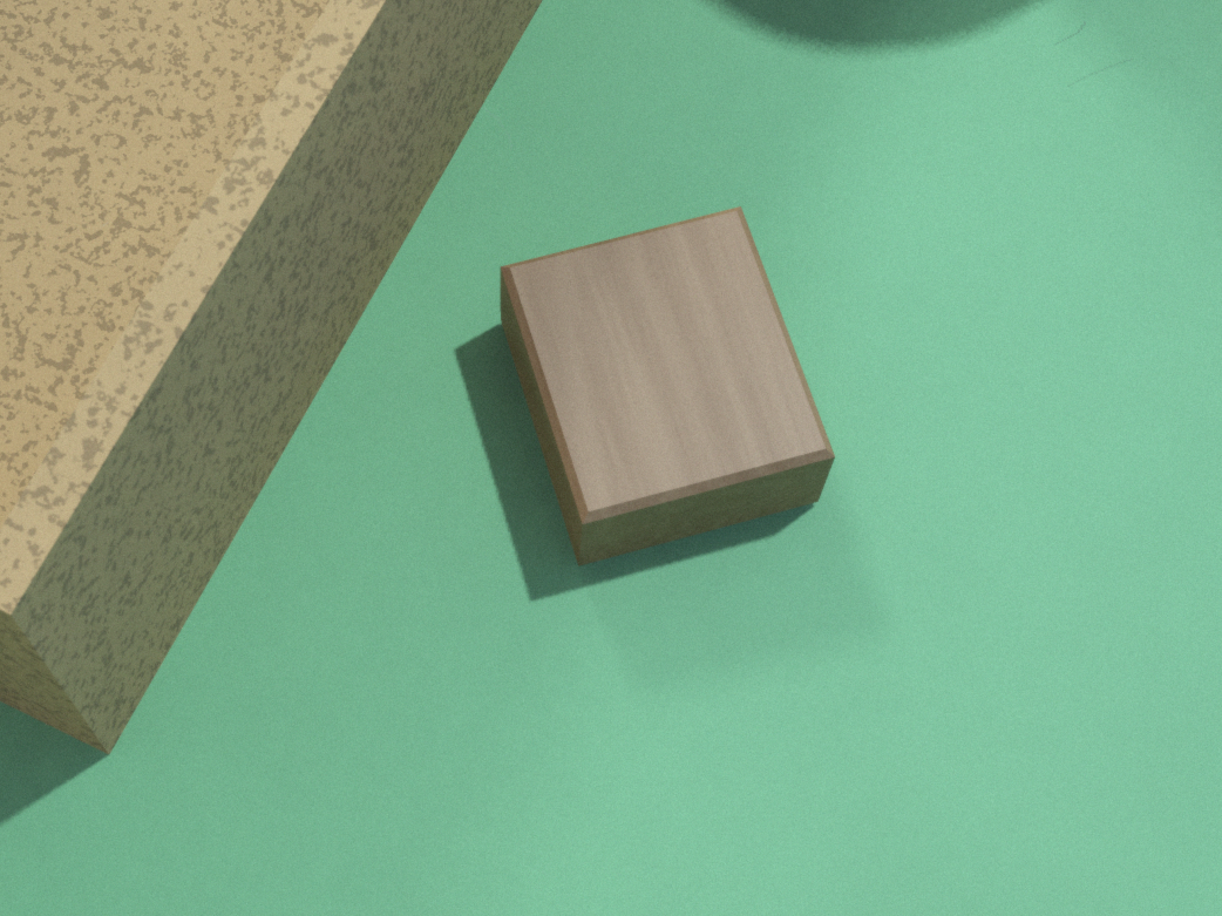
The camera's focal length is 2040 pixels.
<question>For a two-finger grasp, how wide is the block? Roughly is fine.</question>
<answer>5 centimetres</answer>
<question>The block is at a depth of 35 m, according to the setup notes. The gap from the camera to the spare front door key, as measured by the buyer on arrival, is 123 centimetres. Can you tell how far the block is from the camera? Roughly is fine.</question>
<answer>35 m can't be right. It looks like about 35 centimetres.</answer>
